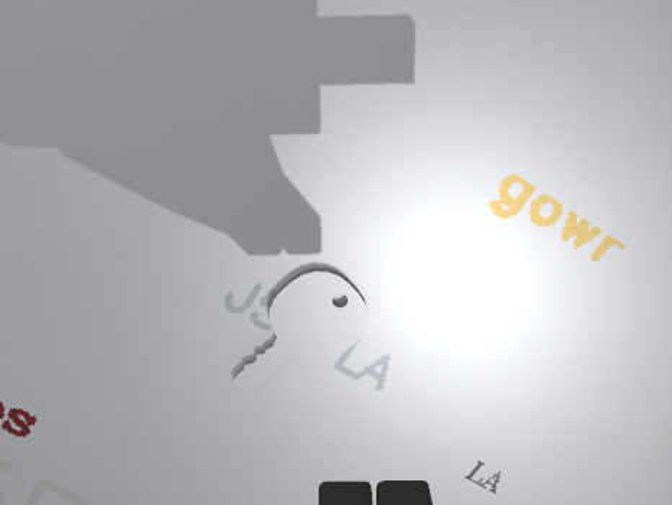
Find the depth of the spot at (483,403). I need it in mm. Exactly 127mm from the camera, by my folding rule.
127mm

